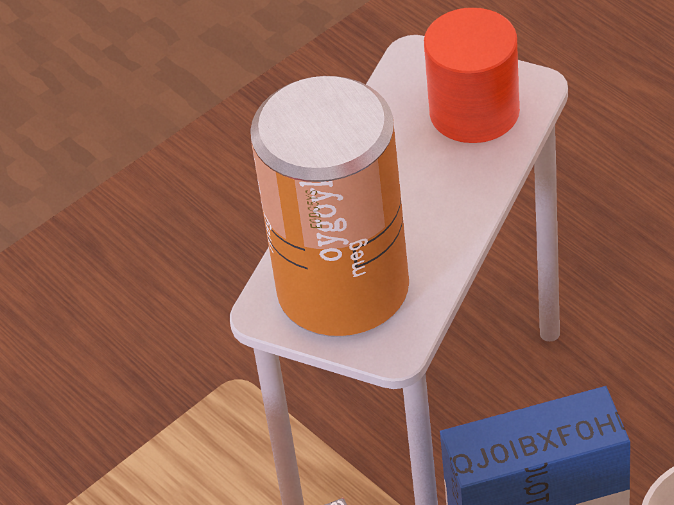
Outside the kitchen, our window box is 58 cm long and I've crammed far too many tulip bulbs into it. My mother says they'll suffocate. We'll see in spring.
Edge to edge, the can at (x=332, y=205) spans 6.5 cm.
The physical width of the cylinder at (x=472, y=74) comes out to 4.7 cm.
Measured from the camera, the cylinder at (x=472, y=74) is 119.4 cm away.
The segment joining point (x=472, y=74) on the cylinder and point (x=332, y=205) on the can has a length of 15.2 cm.
